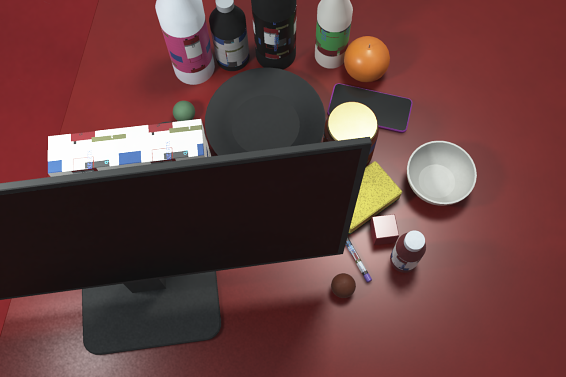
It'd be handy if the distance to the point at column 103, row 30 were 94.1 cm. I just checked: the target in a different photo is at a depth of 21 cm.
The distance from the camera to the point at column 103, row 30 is 127.9 cm.
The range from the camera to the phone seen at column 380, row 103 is 120.4 cm.
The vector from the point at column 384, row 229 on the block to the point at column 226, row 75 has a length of 42 cm.
